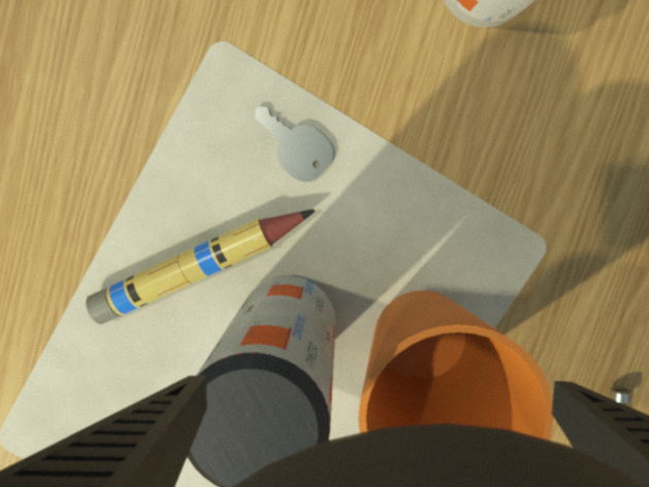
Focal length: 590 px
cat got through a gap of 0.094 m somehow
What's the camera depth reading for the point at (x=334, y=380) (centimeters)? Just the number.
33.9
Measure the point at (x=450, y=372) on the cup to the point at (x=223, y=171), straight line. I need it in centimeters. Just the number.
16.7
